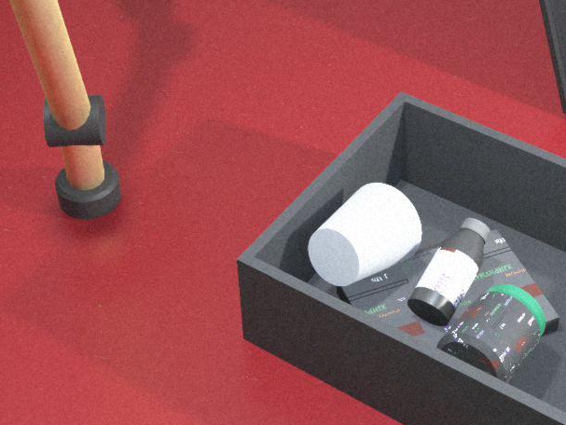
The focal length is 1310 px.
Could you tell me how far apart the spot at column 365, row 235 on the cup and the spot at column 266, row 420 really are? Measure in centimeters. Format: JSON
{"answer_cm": 20.5}
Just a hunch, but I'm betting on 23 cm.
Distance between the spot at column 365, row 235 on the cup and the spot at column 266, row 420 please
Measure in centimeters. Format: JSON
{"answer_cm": 20.5}
